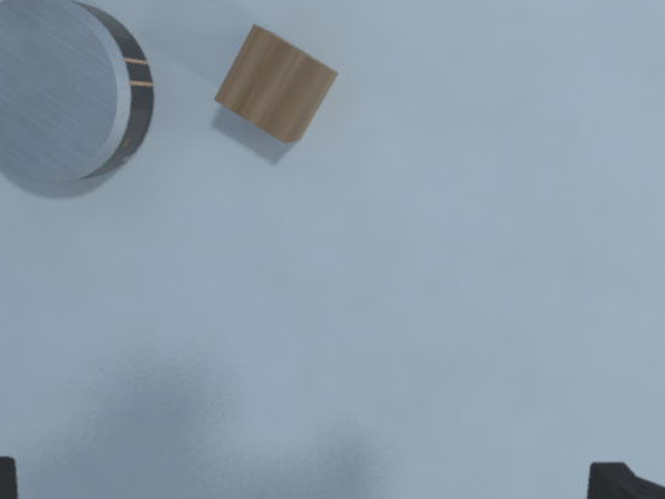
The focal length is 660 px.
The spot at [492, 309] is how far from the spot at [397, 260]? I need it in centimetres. 5.2
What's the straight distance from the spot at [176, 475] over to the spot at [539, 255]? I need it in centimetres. 22.8
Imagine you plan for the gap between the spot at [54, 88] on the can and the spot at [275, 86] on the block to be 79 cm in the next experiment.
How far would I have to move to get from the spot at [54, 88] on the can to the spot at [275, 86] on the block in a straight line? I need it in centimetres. 10.2
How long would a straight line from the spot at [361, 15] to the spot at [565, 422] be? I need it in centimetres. 22
